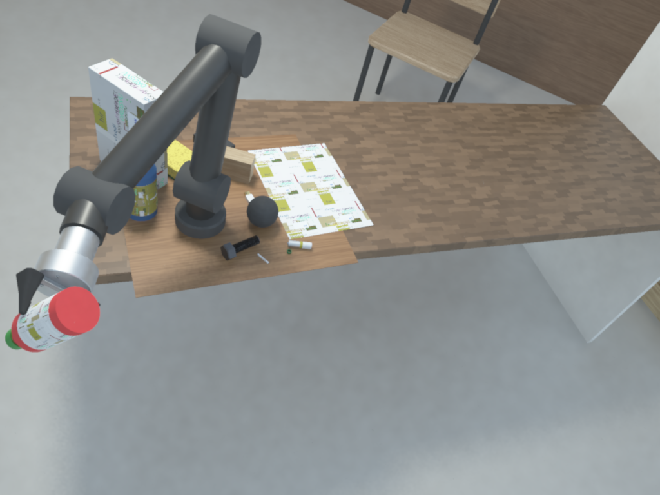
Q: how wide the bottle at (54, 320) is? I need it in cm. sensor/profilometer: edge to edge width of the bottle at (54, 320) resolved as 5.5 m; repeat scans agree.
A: It looks closer to 5.5cm, so I'd double-check that 5.5 m.
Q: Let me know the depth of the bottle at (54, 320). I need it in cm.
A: approx. 63.1cm
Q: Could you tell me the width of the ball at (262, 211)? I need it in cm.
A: approx. 6.6cm
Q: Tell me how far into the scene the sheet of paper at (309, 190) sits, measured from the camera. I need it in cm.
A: approx. 127.1cm
